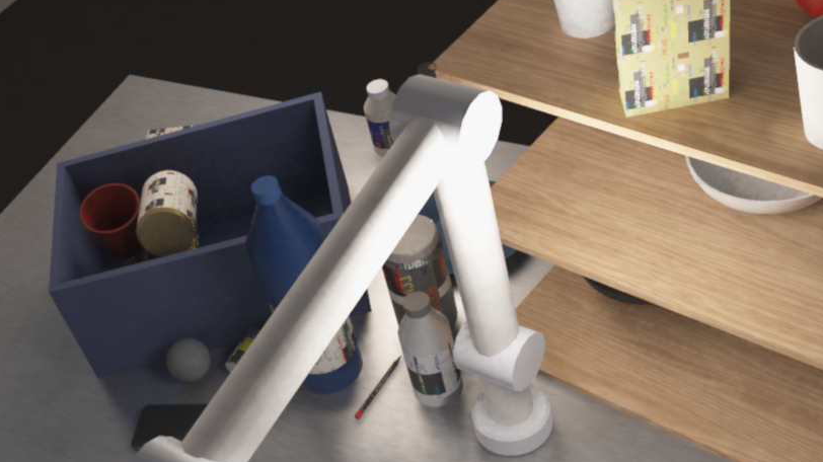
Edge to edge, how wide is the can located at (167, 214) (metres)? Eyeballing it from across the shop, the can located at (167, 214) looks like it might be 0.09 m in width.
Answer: 0.07 m
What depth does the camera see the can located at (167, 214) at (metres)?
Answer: 1.55 m
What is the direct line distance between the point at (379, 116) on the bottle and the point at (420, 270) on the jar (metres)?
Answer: 0.38 m
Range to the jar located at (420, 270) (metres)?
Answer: 1.46 m
